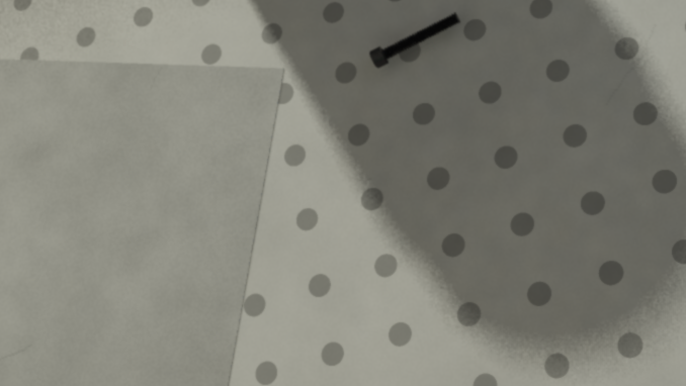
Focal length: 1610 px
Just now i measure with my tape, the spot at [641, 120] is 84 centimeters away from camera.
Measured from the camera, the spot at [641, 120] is 84 centimeters away.
